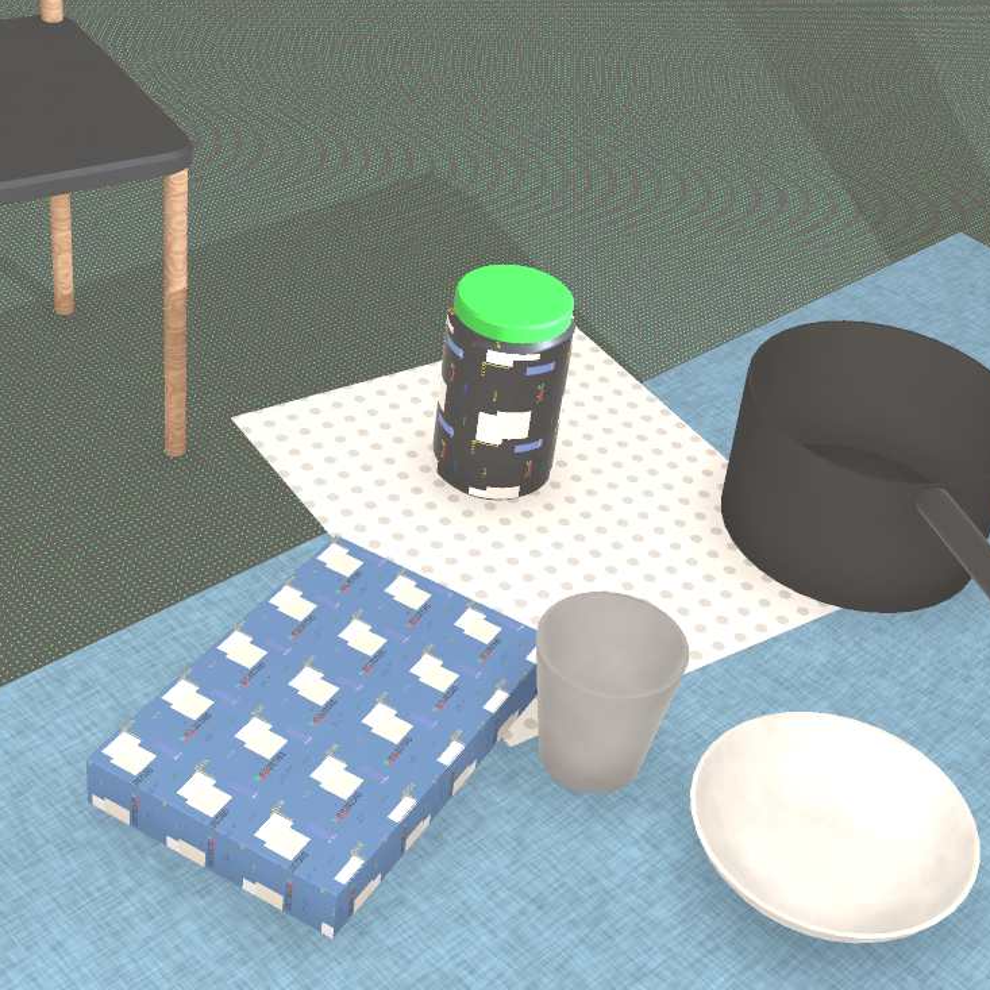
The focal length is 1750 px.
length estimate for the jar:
16.6 centimetres
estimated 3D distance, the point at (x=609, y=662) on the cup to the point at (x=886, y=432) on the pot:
38.5 centimetres
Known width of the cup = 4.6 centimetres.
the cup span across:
4.6 centimetres
